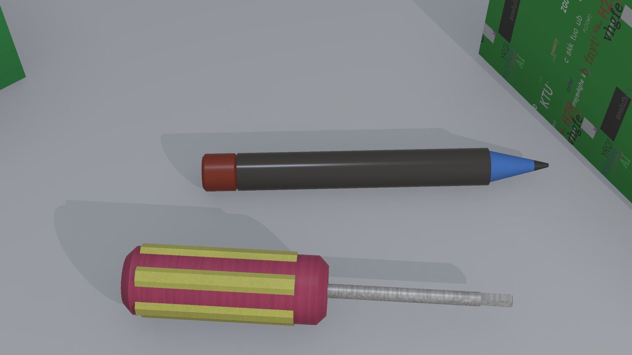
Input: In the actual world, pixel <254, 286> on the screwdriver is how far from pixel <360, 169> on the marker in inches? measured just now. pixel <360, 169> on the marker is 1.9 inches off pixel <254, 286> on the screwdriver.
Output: 1.9 inches
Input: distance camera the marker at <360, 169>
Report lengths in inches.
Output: 10.2 inches
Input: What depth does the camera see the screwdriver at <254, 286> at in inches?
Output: 9 inches
